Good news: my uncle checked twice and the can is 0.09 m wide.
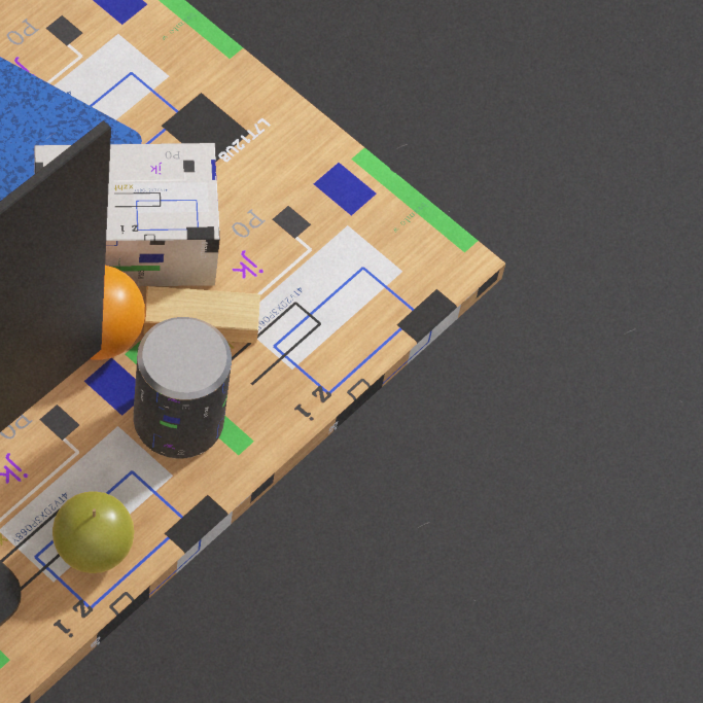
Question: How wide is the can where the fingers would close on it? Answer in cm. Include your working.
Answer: Actual size = 9.0 cm, as given
So the width is 9.0 cm.
